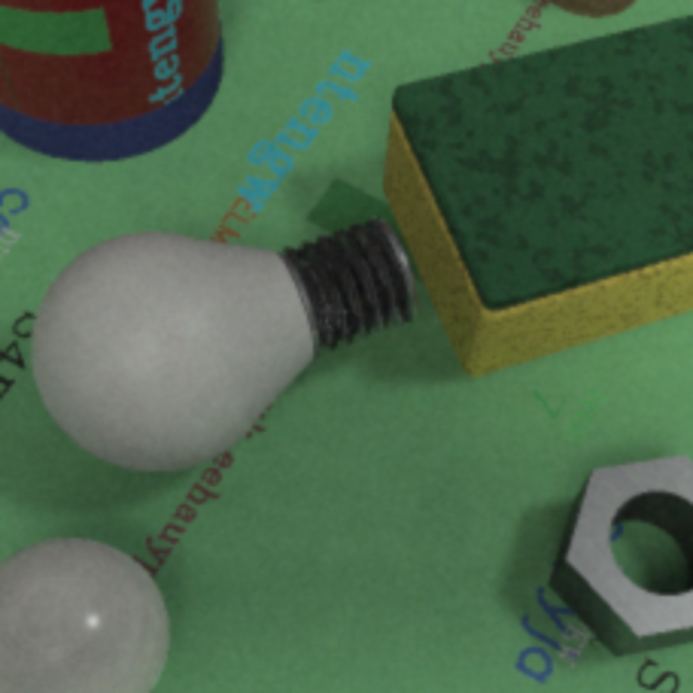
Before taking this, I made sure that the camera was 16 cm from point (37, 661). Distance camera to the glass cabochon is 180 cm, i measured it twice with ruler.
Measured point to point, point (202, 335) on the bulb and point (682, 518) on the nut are 9 cm apart.
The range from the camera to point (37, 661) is 16 cm.
